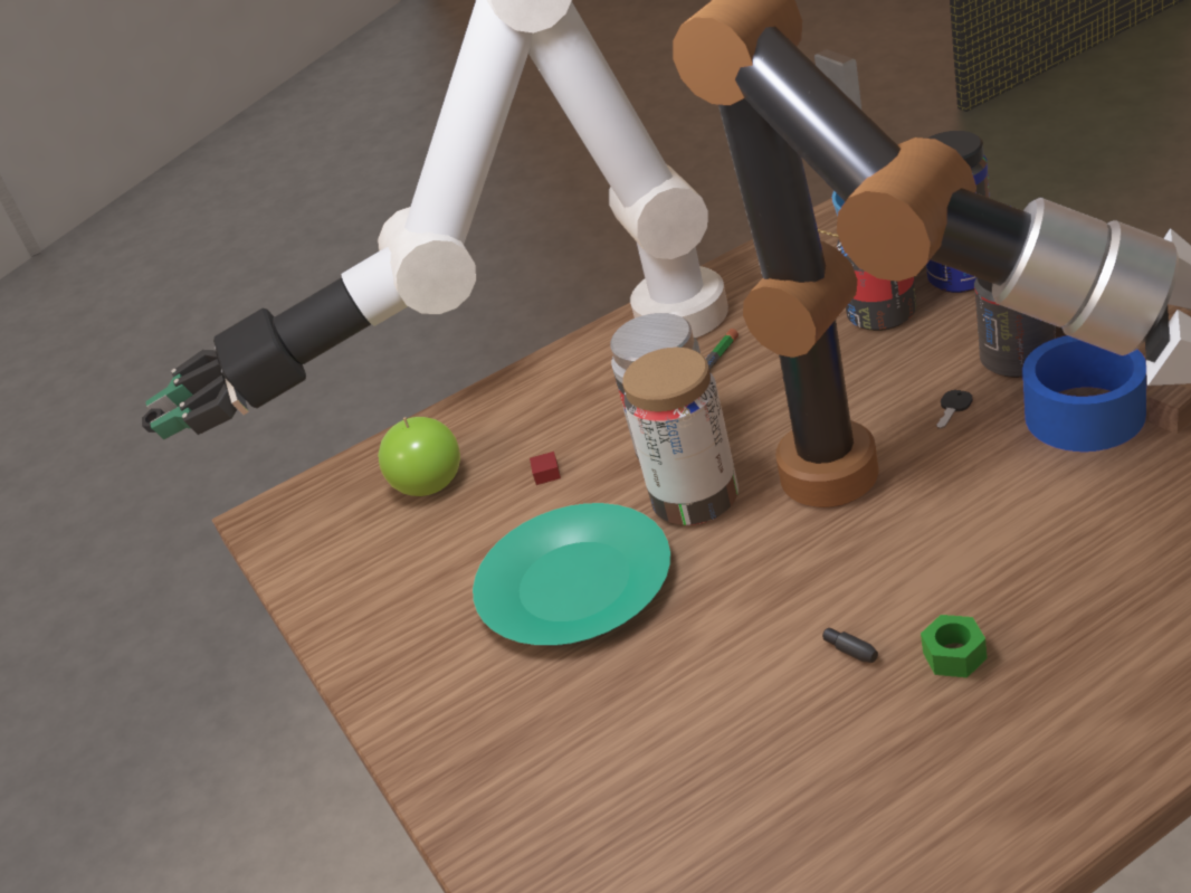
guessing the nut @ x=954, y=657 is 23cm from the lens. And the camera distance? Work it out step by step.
Physical size ≈ 4.3 cm
Endpoints: (922, 646), (985, 646)
Size in pixels = 985 - 922 = 63 px
Focal length ≈ 1400 px
Depth = focal length × physical size / size in pixels = 1400 × 4.3 / 63 = 95.6 cm
